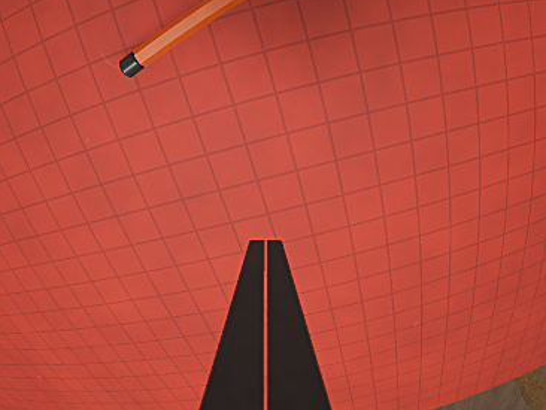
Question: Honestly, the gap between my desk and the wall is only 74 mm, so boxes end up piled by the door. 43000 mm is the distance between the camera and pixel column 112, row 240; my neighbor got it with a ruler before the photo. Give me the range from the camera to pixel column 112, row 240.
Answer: I think there's been a mix-up: it looks like 235 mm, not 43000 mm.

